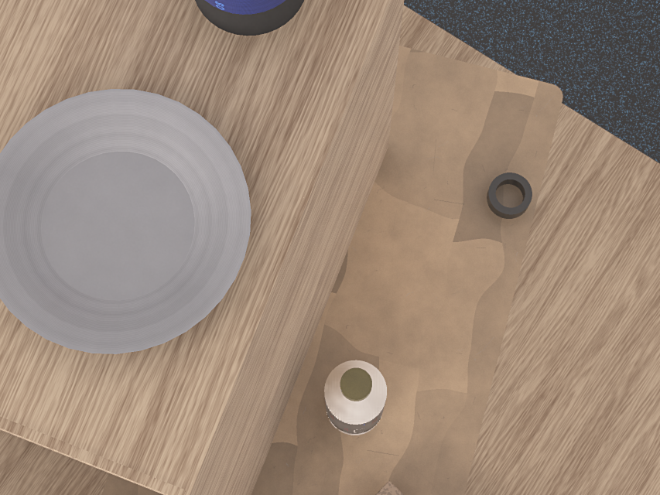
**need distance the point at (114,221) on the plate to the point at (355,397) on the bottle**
371mm.

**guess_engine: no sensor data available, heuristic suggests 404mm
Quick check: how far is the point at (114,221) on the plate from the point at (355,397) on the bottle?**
371mm.

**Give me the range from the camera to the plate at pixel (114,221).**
971mm.

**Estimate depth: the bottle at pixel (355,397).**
1255mm.

